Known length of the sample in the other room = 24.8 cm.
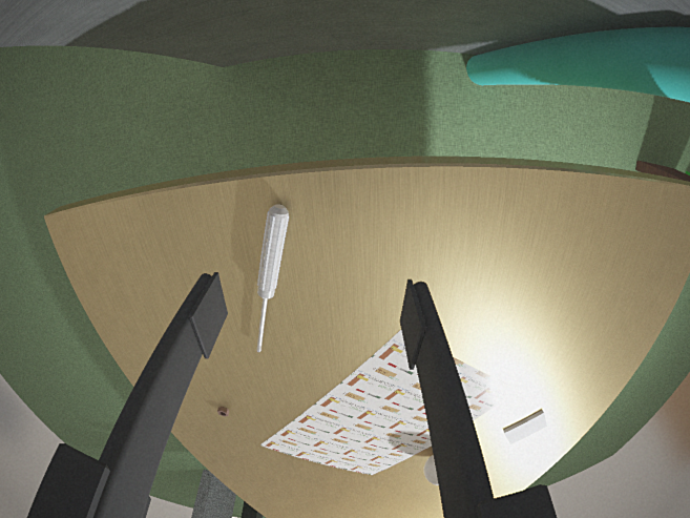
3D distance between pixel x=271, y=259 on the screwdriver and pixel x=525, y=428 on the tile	46.2 cm
